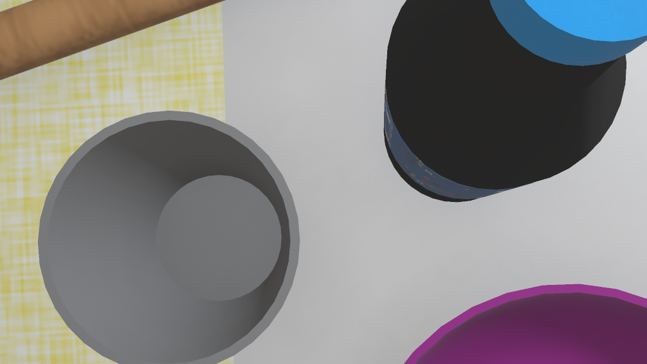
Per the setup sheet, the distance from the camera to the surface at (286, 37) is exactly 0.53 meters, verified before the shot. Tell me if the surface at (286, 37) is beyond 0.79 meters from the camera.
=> nope
